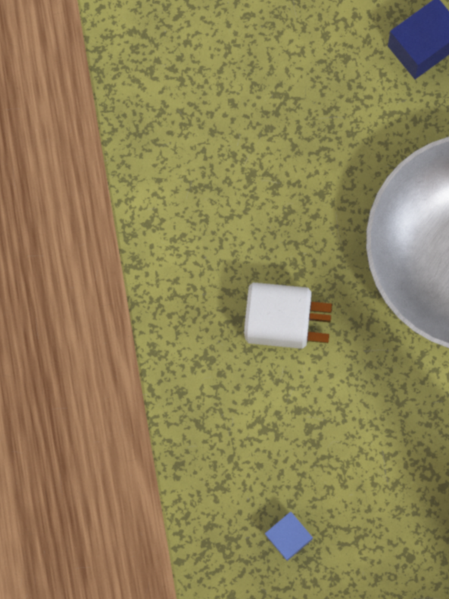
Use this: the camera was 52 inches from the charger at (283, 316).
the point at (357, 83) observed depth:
56 inches.
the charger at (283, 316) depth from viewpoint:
52 inches.
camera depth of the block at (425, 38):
54 inches.
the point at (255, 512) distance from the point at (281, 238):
9 inches.
